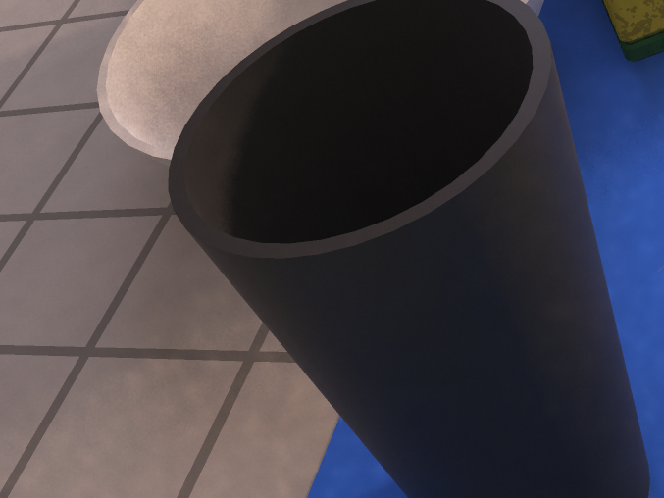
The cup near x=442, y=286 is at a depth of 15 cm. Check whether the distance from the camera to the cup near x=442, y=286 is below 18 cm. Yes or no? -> yes
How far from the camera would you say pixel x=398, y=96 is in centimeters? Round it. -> That's 19 cm.
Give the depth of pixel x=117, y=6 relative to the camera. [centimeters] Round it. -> The depth is 40 cm.
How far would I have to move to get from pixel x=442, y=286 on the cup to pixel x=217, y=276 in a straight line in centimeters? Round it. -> Straight line: 14 cm.
